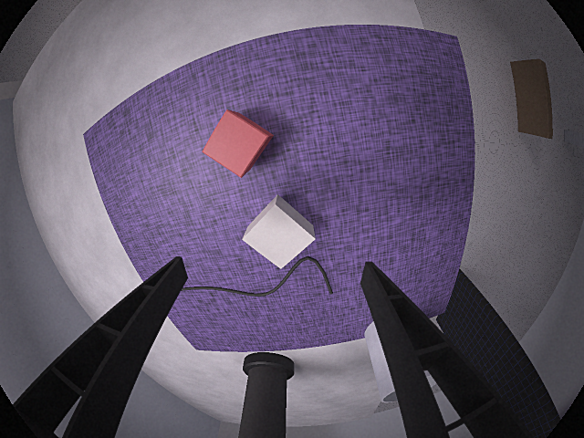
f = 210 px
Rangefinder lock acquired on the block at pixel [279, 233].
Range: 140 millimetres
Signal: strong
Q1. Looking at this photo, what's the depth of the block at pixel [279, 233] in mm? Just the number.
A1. 140

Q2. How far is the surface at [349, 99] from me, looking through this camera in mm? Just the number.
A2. 122

